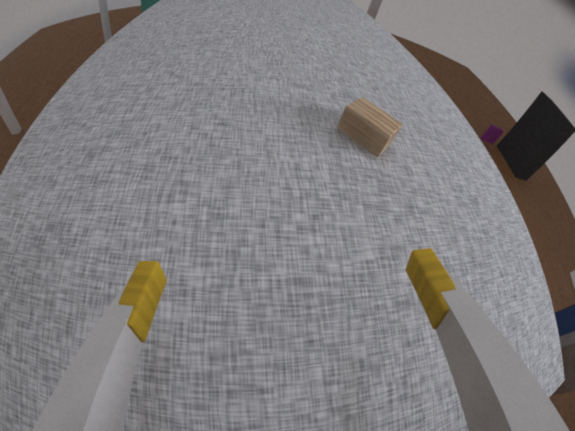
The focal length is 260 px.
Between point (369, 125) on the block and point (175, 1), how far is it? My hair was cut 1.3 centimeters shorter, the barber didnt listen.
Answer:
~60 centimeters
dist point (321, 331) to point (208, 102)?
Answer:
~22.3 centimeters
